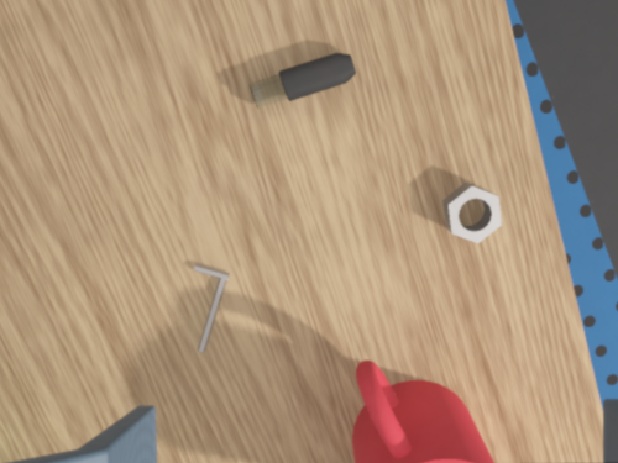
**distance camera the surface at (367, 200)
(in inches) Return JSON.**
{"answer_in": 12.3}

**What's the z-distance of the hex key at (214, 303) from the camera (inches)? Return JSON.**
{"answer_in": 12.6}

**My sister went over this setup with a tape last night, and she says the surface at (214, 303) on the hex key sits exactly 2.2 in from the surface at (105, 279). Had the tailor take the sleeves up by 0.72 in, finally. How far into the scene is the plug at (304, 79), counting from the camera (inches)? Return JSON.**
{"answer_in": 11.6}

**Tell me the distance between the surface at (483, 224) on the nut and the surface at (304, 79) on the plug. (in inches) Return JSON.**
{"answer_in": 4.6}

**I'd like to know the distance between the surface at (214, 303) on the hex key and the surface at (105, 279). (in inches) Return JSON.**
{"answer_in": 2.2}

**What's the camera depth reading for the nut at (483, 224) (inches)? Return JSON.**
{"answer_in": 12.3}

